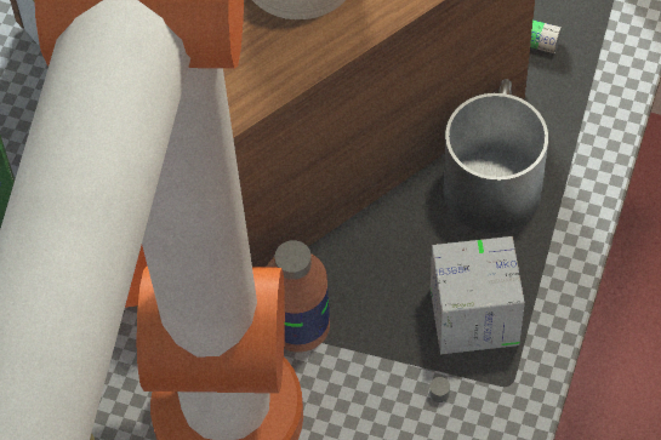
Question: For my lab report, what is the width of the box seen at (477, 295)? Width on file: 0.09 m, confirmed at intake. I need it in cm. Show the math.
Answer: Actual size = 9.0 cm (given)
So the width is 9.0 cm.
